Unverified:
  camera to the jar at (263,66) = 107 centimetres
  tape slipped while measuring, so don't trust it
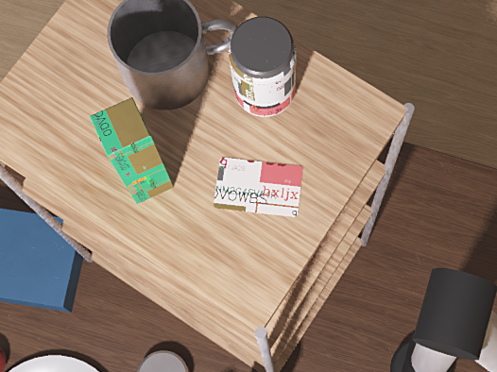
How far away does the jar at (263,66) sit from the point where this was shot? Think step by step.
Real span ≈ 6.1 cm
Opposite edges: (231, 66), (295, 66)
Apparent span = 295 - 231 = 64 px
Focal length ≈ 1020 px
Depth = focal length · real span / apparent span = 1020 · 6.1 / 64 = 97.2 cm
